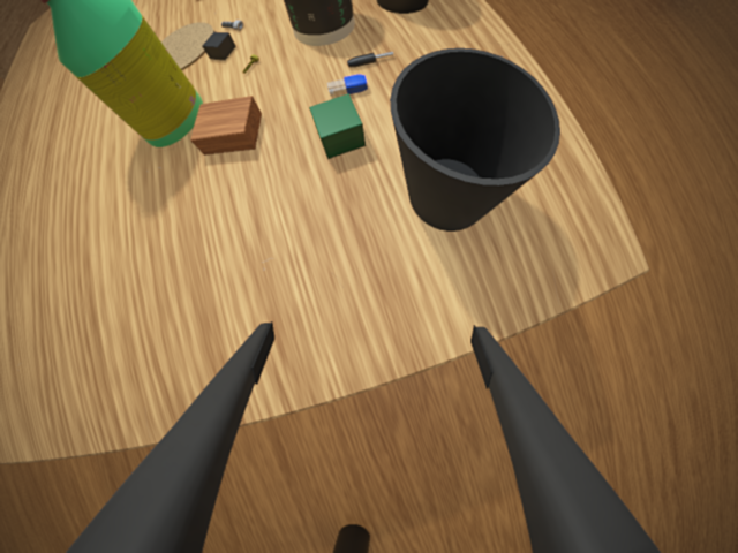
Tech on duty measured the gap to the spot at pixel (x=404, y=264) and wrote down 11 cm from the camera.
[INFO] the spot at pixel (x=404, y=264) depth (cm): 11
